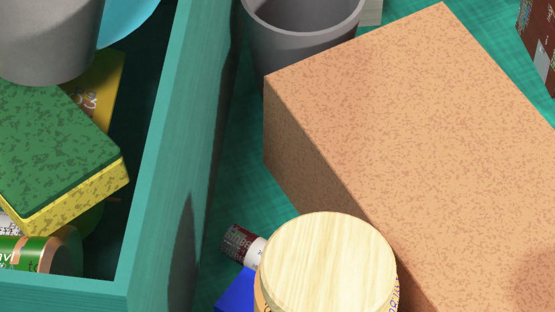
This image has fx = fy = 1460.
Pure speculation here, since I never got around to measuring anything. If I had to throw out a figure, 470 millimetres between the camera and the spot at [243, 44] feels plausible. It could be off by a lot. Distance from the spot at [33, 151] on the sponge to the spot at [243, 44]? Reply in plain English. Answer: Measured in 3D, the distance from the spot at [33, 151] on the sponge to the spot at [243, 44] is 274 millimetres.
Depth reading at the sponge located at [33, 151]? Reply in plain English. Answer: Relative to the camera, the sponge located at [33, 151] sits at a depth of 764 millimetres.
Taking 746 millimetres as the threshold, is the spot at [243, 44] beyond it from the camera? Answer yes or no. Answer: Yes
